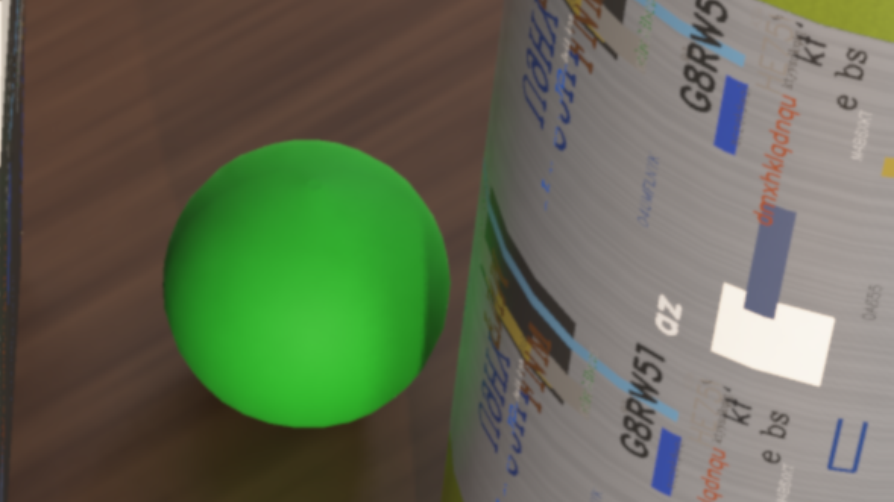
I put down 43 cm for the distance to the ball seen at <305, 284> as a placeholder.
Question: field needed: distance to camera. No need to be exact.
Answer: Approximately 55 cm.

